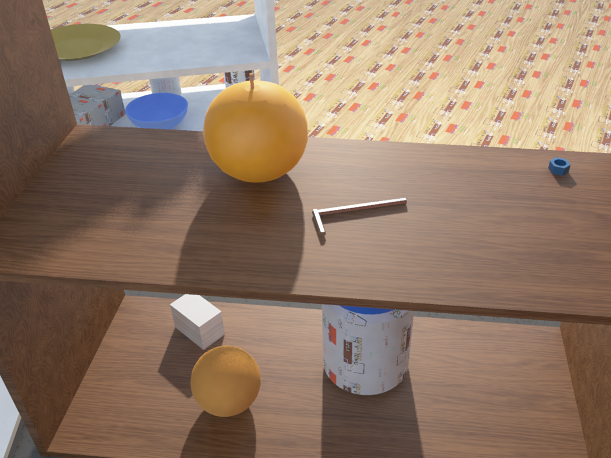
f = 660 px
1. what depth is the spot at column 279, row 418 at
Its depth is about 54.4 cm.
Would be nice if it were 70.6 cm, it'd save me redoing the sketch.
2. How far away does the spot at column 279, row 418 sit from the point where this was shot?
The camera is 54.4 cm from the spot at column 279, row 418.
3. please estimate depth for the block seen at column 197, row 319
Looks like 59.3 cm.
